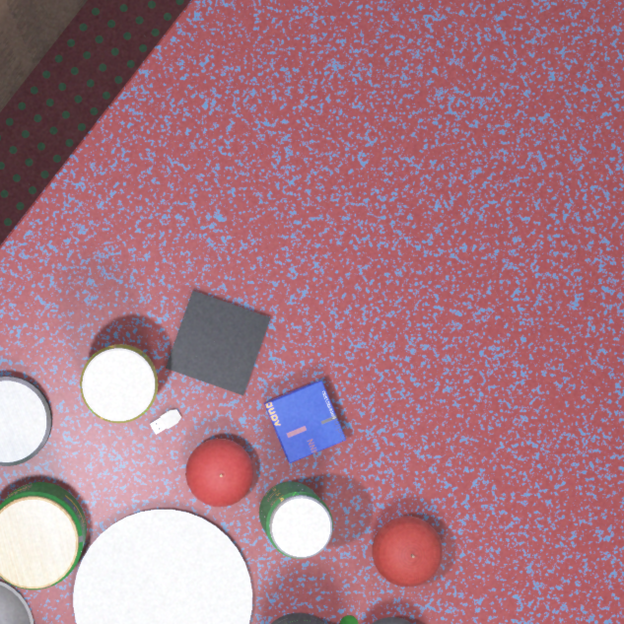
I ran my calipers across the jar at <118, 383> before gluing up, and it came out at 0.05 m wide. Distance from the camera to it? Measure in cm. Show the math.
Actual span ~ 5.0 cm (from the question)
Endpoints: (80, 383), (157, 383)
Span in pixels = 157 - 80 = 77 px
Focal length ~ 1910 px
Distance from the camera = focal length * actual span / span in pixels = 1910 * 5.0 / 77 = 124.0 cm
